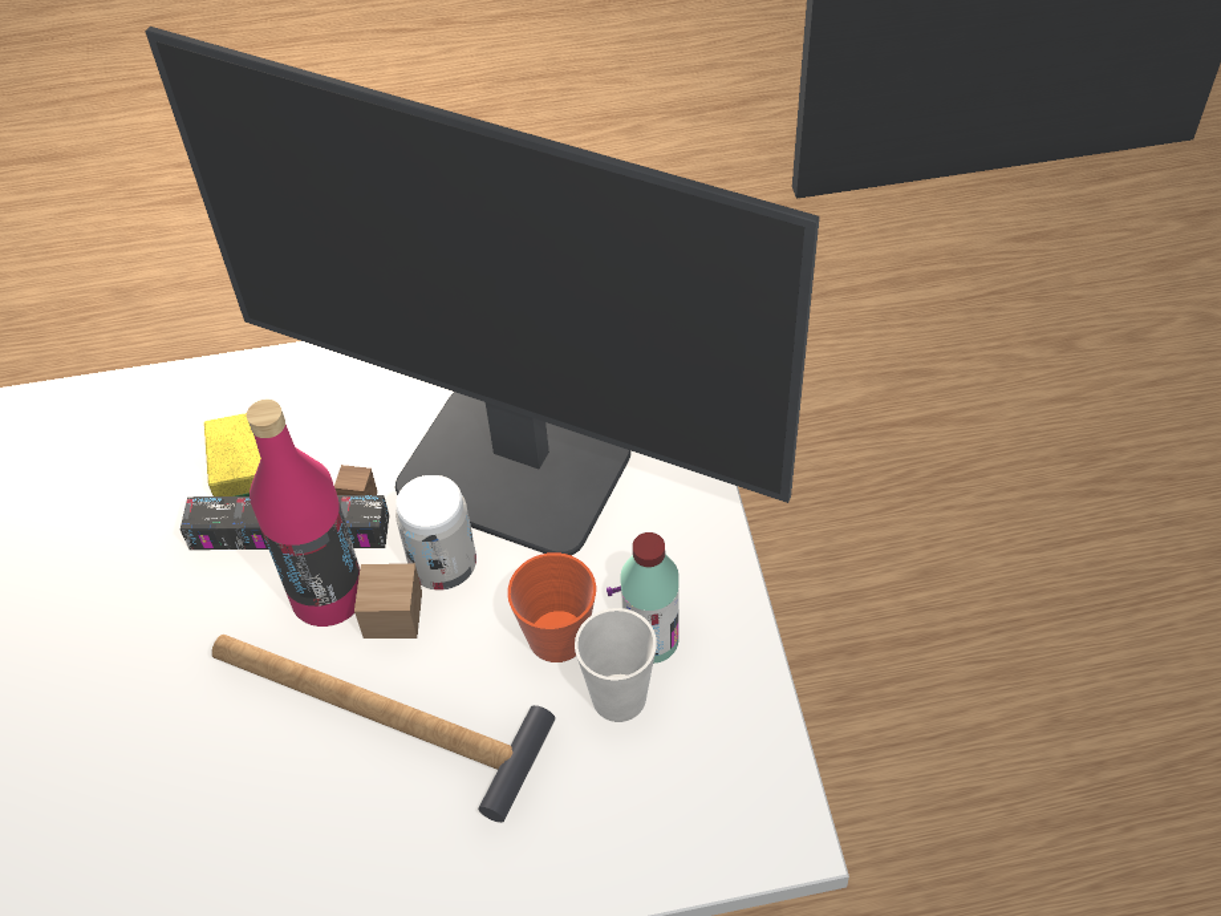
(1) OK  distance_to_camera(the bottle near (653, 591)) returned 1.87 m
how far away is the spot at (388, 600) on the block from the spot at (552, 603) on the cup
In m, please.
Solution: 0.22 m
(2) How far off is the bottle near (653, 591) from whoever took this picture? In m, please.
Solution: 1.87 m
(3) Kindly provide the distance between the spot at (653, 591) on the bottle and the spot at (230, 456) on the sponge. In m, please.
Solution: 0.7 m
